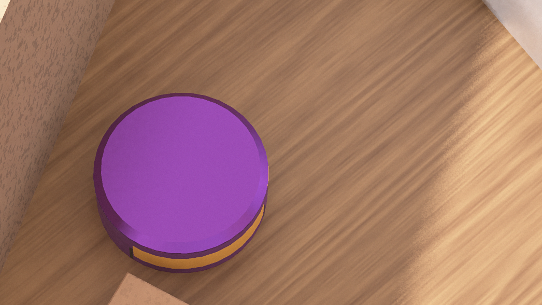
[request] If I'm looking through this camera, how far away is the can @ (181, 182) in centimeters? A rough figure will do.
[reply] 84
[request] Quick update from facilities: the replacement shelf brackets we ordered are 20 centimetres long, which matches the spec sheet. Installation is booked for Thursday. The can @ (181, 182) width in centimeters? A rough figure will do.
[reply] 8
